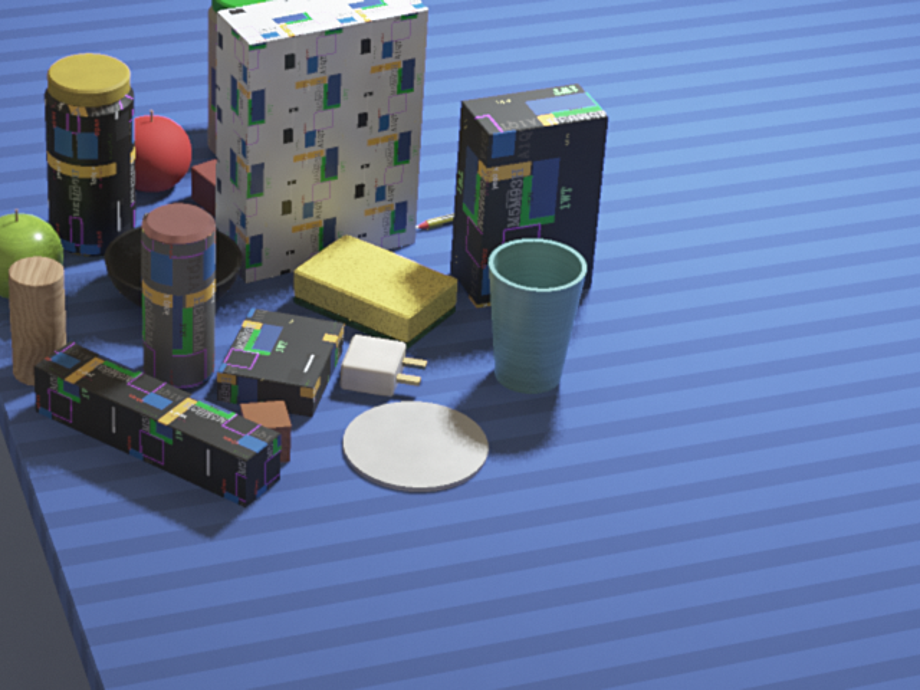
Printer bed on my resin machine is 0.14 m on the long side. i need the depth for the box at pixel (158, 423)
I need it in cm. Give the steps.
True size ≈ 5.5 cm
Opposite edges: (141, 458), (172, 387)
Size in the image = √((172 − 141)² + (458 − 387)²) = 77 px
Focal length ≈ 2580 px
Depth = focal length × true size ÷ size in the image = 2580 × 5.5 ÷ 77 = 184.3 cm
